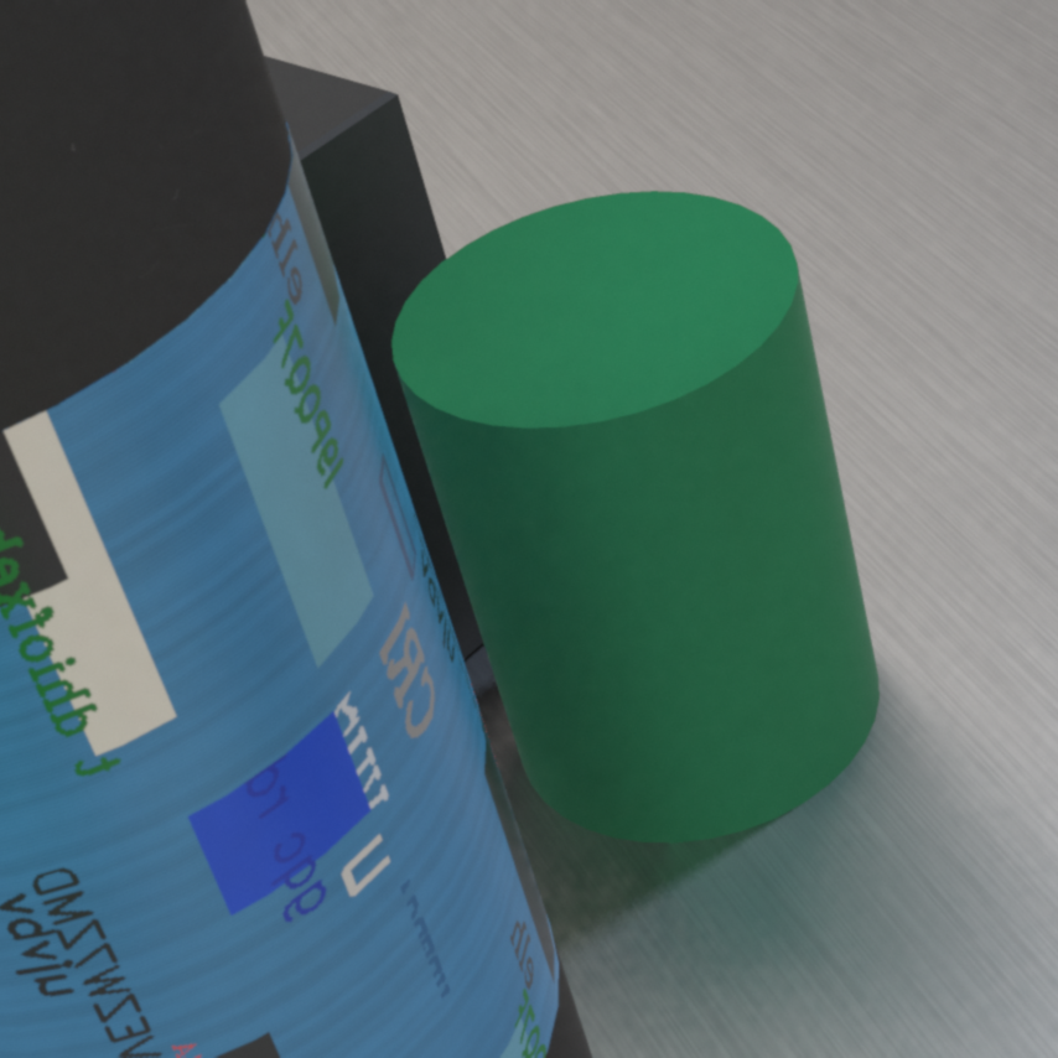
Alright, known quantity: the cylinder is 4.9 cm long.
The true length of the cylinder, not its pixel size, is 4.9 cm.
